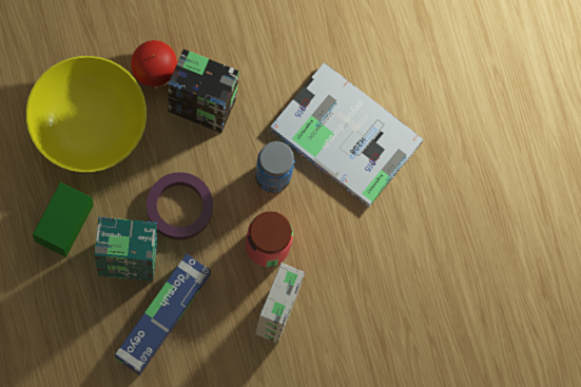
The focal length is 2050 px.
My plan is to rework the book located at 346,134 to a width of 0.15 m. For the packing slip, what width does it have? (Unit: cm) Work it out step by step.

Distance from the camera: about 338.2 cm
Edge pixels: (320, 168), (372, 100)
Apparent size = sqrt((372 - 320)^2 + (168 - 100)^2) = 86 px
Real size = distance from the camera * apparent size / focal length = 338.2 * 86 / 2050 = 14.2 cm
